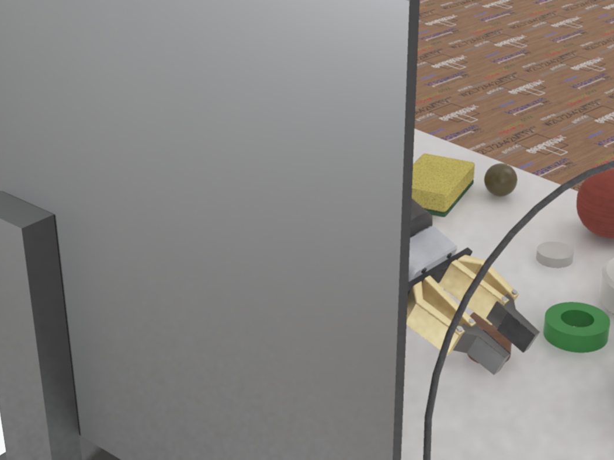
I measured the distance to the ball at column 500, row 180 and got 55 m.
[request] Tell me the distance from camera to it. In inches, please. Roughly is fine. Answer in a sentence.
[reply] About 55 inches, going by the photo. Is 55 m a typo?
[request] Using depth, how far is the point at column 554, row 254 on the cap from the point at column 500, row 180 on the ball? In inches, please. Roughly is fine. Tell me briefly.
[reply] approx 6 inches
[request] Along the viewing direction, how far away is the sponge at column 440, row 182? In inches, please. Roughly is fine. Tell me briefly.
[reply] Maybe 54 inches.
